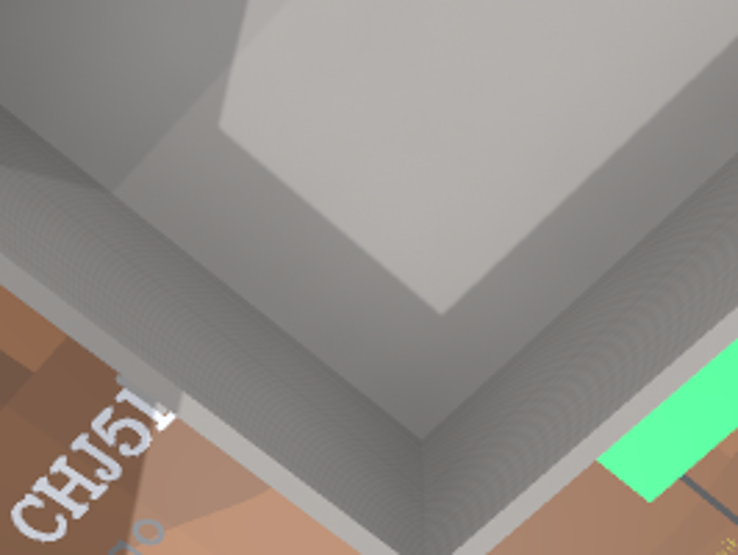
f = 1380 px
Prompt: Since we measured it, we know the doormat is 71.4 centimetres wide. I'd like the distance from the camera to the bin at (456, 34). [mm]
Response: 262

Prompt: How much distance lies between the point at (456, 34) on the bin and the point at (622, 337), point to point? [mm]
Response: 66

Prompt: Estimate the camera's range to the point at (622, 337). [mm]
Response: 259

